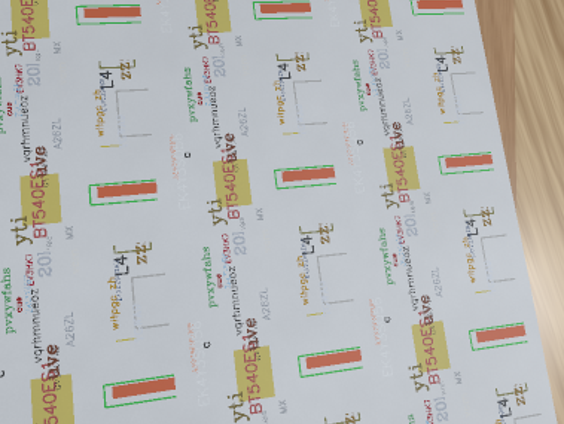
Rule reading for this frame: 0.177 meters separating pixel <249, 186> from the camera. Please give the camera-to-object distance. 0.177 meters
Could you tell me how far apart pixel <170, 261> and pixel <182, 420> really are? 0.047 meters
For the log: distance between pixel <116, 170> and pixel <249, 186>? 0.042 meters
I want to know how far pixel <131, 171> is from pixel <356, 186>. 0.074 meters
